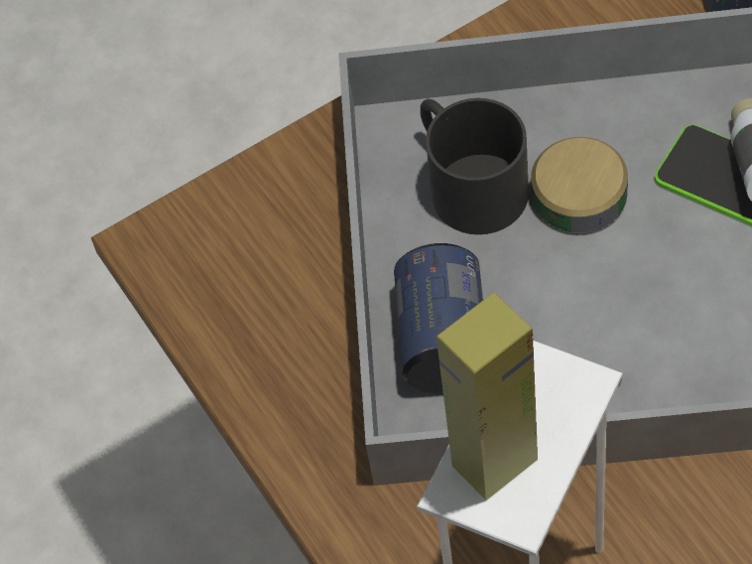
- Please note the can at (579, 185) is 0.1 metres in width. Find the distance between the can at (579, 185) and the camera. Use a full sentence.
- In camera coordinates, the can at (579, 185) has a depth of 2.16 metres.
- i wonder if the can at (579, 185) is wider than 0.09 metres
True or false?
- true
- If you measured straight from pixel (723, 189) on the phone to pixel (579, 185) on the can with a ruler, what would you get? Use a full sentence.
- Taking depth into account, pixel (723, 189) on the phone and pixel (579, 185) on the can are 0.16 metres apart.
